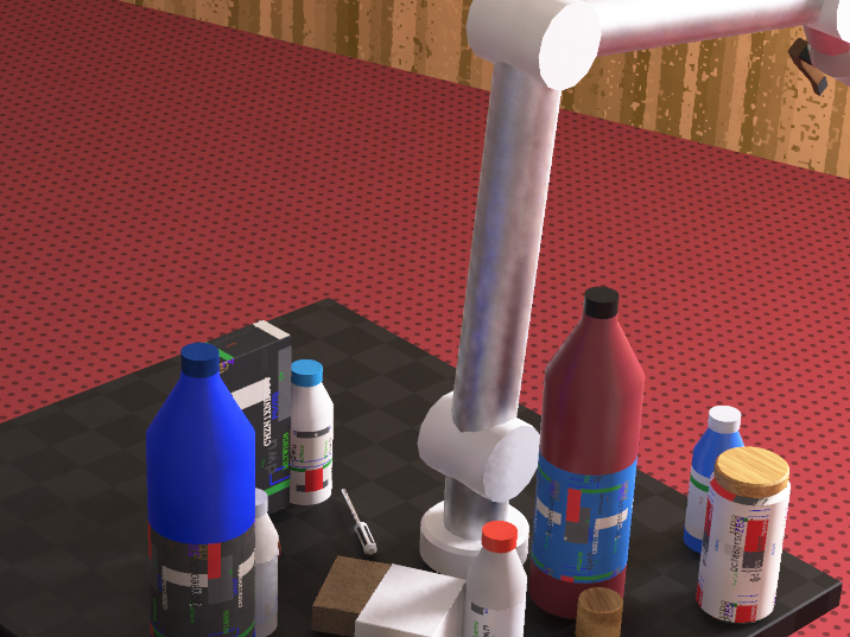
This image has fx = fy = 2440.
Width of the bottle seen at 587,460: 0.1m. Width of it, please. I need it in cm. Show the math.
Physical size ≈ 10.0 cm (from the question)
So the width is 10.0 cm.
